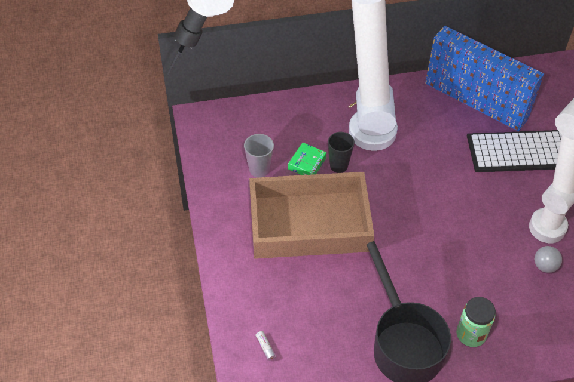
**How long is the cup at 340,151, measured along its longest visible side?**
I'd put the cup at 340,151 at 0.11m.

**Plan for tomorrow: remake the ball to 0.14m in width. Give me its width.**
Probably around 0.06m.

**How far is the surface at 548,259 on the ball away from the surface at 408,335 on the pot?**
Roughly 0.4m.

